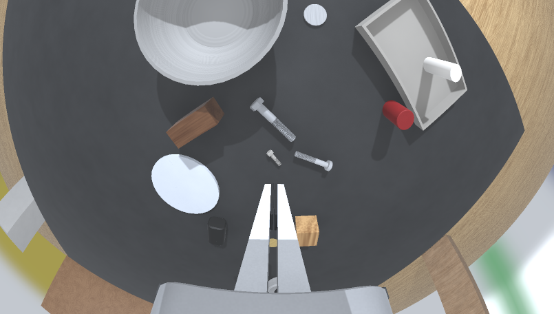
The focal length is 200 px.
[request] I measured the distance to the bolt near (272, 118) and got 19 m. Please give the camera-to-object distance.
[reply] About 18.8 cm, going by the photo. Is 19 m a typo?
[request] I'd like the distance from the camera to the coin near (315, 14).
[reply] Close to 14.4 cm.
